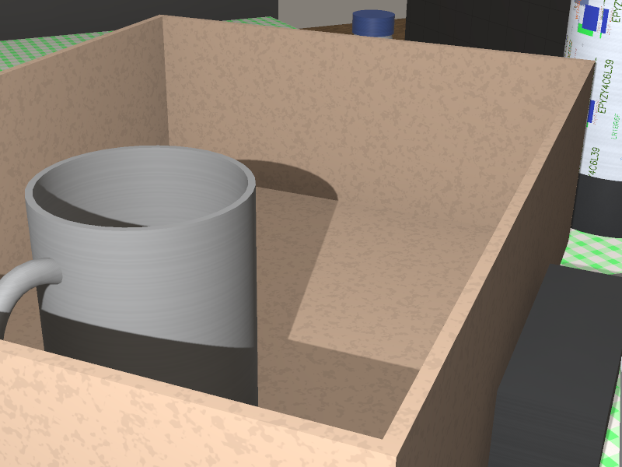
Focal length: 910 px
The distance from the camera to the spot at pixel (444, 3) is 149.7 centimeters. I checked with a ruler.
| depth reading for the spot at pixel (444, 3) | 149.7 centimeters. |
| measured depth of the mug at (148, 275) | 39.6 centimeters. |
